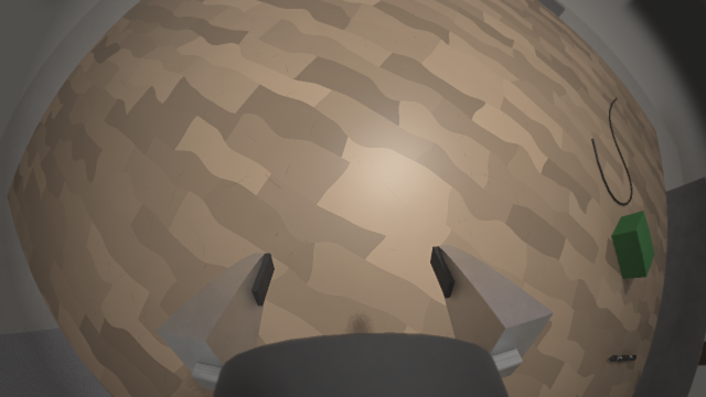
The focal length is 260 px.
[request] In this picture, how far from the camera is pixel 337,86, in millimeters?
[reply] 225
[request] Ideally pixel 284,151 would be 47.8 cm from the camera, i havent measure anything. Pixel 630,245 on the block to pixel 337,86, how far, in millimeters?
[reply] 424
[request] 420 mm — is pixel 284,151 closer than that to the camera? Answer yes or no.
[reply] Yes.
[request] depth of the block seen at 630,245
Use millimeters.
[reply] 192
